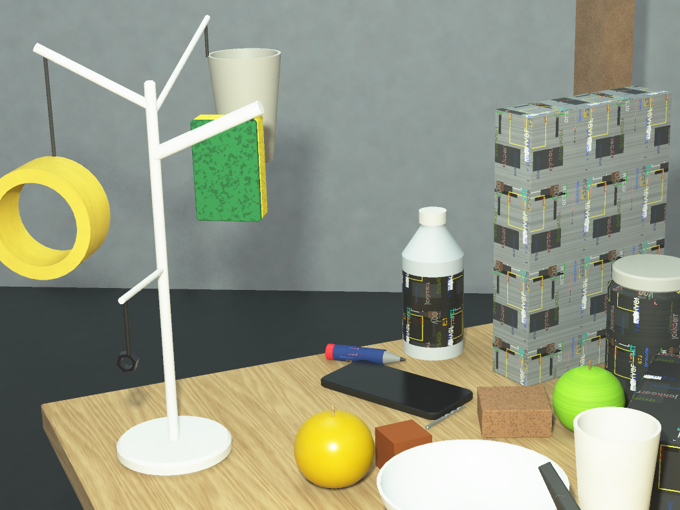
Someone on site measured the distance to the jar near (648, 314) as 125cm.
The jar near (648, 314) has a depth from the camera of 125cm.
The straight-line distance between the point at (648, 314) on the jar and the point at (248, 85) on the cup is 45cm.
